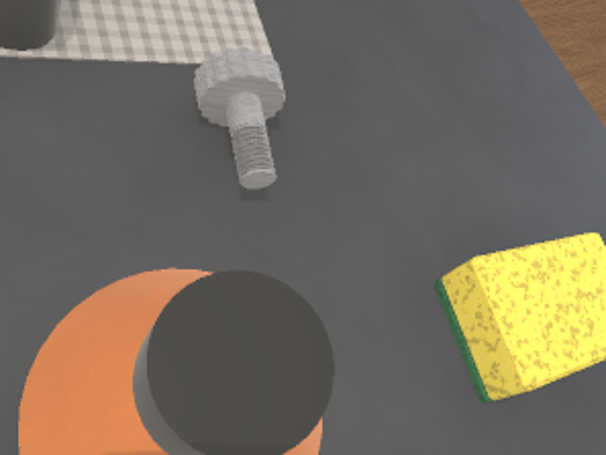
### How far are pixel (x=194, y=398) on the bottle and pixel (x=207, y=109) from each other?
approximately 19 centimeters

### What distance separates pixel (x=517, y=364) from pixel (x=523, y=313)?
approximately 2.5 centimeters

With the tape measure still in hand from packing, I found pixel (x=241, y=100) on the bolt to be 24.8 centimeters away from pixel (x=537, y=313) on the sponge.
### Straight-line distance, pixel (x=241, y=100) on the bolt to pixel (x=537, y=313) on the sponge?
24.8 centimeters

